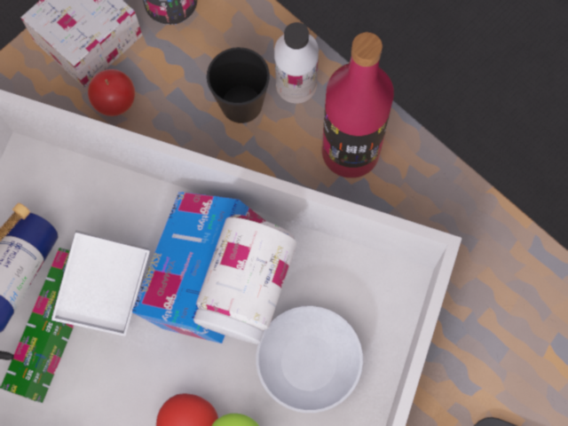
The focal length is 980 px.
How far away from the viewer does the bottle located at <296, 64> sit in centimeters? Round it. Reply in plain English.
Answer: 120 cm.
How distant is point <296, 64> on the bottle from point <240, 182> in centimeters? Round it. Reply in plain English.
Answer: Just about 16 cm.
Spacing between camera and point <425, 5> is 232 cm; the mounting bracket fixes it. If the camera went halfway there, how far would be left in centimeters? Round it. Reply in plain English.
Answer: Going by the figure you gave, it's 116 cm.
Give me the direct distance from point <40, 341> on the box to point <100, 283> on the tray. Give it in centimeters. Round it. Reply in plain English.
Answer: It comes to 10 cm.
